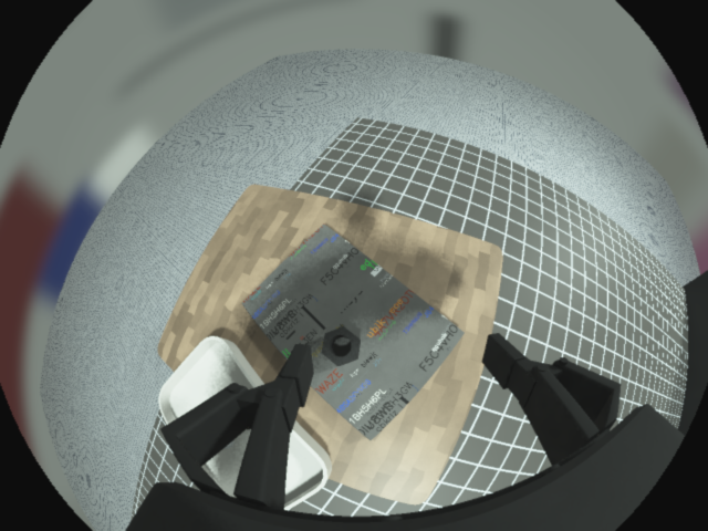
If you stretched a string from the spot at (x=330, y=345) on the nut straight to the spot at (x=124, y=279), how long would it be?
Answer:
88.7 inches
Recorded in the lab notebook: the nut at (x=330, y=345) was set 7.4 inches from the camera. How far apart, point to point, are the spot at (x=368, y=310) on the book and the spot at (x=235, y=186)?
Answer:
61 inches
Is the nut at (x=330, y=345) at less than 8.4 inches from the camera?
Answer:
yep
